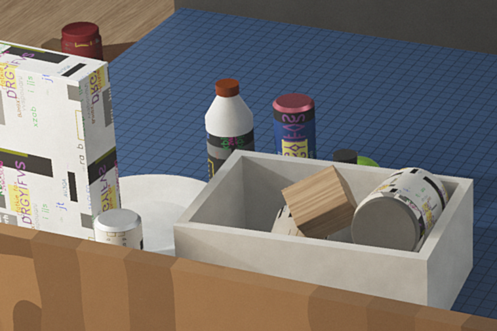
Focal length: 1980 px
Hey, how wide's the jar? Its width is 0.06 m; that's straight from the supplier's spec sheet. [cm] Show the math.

Actual span = 6.0 cm (given)
No estimate is needed, so the answer is 6.0 cm.
